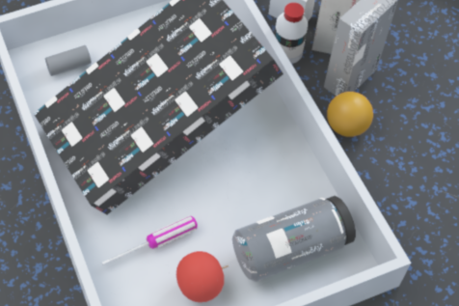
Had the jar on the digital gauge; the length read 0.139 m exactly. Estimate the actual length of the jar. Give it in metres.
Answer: 0.139 m
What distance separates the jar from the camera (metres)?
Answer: 0.995 m
